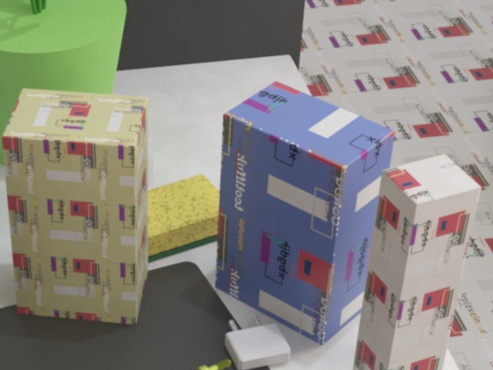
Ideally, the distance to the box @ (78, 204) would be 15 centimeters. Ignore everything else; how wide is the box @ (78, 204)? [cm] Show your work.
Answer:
Depth ≈ 90.3 cm
Opposite edges: (8, 206), (148, 206)
Apparent size = 148 - 8 = 140 px
Focal length ≈ 1240 px
Physical size = depth * apparent size / focal length = 90.3 * 140 / 1240 = 10.2 cm
